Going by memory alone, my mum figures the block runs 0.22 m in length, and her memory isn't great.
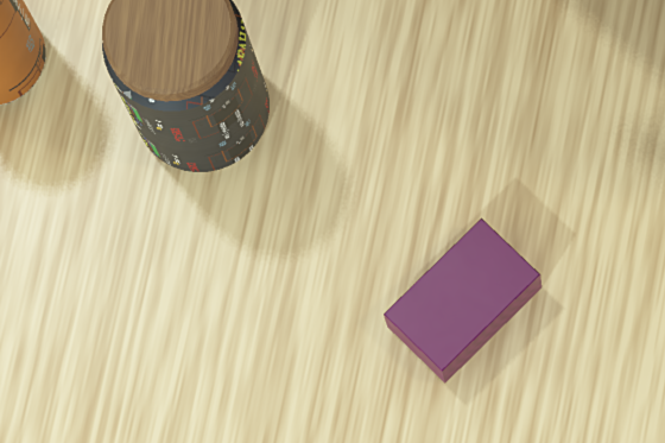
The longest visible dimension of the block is 0.07 m.
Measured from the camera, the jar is 1.49 m away.
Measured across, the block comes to 0.04 m.
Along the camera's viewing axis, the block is 1.55 m out.
